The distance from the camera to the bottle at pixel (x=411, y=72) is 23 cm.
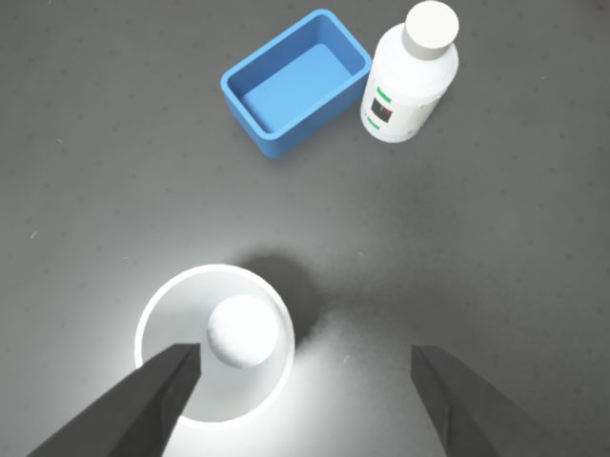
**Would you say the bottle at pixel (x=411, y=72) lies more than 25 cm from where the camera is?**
no

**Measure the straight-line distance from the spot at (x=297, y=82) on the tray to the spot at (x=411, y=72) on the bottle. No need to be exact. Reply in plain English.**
11 cm

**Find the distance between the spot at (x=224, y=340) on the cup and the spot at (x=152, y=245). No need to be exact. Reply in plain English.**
Straight line: 8 cm.

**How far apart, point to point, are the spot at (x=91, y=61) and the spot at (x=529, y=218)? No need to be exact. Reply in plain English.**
Straight line: 35 cm.

